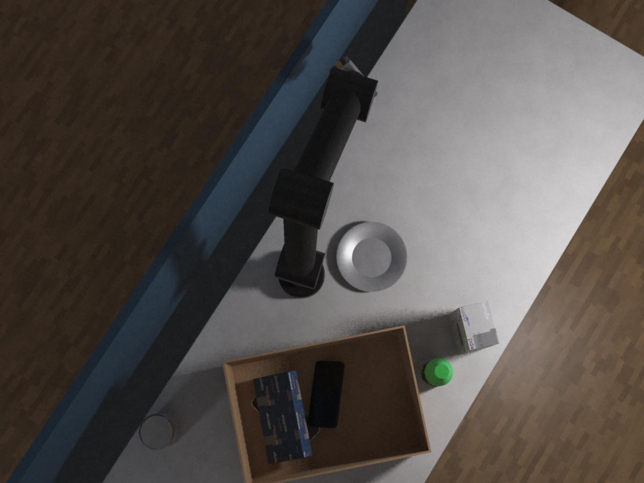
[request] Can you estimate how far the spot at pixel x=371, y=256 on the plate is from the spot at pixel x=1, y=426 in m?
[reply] Just about 1.27 m.
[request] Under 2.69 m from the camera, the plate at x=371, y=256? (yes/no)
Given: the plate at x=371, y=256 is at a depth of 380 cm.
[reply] No
